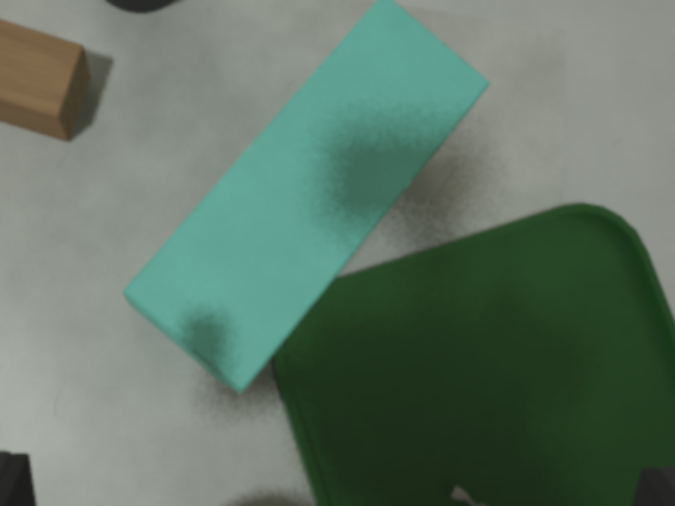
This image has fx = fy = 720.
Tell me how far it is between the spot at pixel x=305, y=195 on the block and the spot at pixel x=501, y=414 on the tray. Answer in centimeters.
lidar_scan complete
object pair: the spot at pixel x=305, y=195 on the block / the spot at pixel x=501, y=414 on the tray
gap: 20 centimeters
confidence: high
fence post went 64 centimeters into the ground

20 centimeters

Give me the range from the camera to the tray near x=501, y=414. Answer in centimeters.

44 centimeters

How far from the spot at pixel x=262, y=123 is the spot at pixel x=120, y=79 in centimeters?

8.8 centimeters

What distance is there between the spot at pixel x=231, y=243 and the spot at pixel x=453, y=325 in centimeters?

17.8 centimeters

